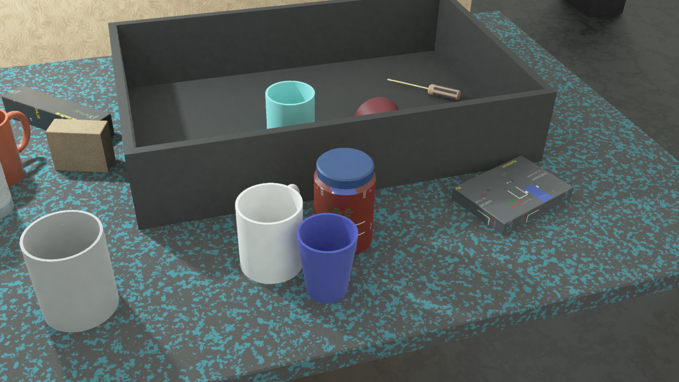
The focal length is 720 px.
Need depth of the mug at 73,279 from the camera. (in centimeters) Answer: Roughly 77.1 centimetres
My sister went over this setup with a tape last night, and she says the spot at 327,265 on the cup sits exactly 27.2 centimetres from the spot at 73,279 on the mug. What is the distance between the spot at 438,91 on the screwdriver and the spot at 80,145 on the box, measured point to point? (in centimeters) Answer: Roughly 58.4 centimetres
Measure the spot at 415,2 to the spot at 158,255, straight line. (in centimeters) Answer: Roughly 69.1 centimetres
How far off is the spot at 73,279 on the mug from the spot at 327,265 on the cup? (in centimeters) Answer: 27.2 centimetres
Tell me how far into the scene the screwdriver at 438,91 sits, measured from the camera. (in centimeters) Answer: Roughly 123.6 centimetres
